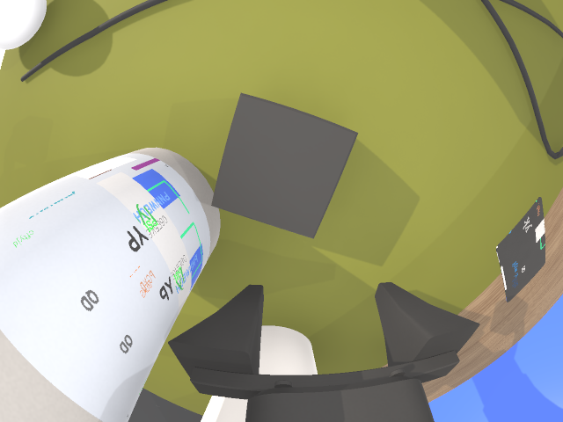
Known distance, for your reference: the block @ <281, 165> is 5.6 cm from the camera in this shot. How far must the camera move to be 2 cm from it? Going by the figure you gave, it's 3.6 cm.
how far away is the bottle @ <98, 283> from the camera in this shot It's 2.7 cm away.
